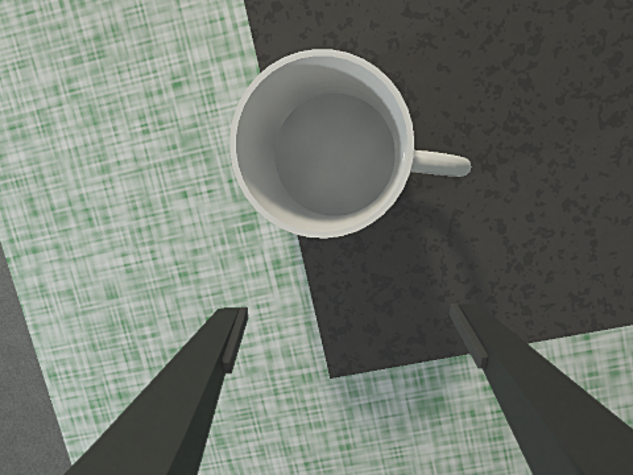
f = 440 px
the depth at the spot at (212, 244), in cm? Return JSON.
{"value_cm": 32.9}
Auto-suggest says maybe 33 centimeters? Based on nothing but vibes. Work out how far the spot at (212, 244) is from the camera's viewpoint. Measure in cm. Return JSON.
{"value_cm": 32.9}
